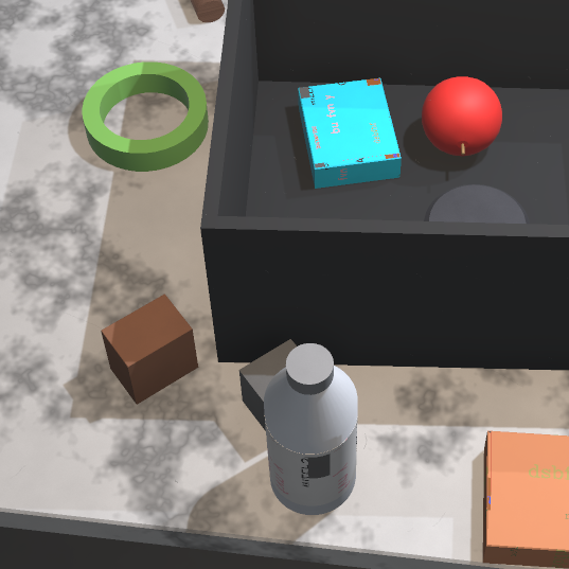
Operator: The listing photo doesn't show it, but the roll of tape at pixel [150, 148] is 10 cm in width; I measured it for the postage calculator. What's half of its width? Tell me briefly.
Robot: Going by the figure you gave, it's 5 cm.
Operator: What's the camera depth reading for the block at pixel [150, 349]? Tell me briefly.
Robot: The camera is 93 cm from the block at pixel [150, 349].
